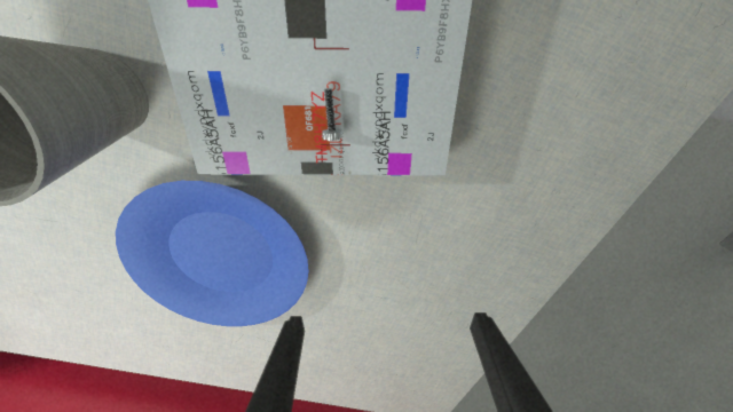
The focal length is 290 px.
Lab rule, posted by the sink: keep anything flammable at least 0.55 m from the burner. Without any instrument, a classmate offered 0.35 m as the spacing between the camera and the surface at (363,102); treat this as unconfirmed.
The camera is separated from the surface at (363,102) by 0.213 m.
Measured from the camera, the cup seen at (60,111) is 0.161 m away.
